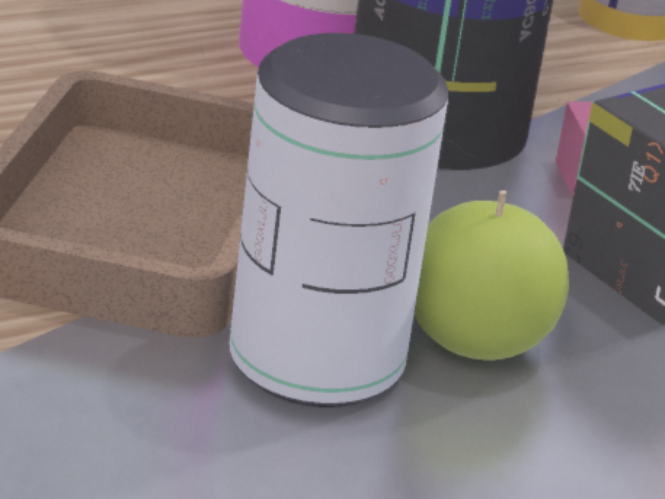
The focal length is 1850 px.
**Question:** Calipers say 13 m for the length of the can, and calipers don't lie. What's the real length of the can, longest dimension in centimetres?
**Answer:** About 13.3 centimeters, going by the photo. Is 13 m a typo?

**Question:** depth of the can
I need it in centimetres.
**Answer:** around 62.4 centimeters

